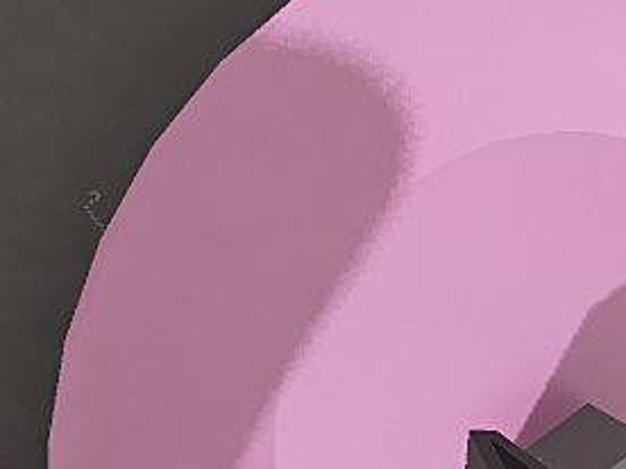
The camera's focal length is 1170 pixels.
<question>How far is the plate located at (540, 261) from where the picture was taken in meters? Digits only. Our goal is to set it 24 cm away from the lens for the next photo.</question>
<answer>0.268</answer>
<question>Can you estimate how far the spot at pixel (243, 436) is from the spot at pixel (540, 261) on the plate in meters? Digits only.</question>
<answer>0.077</answer>
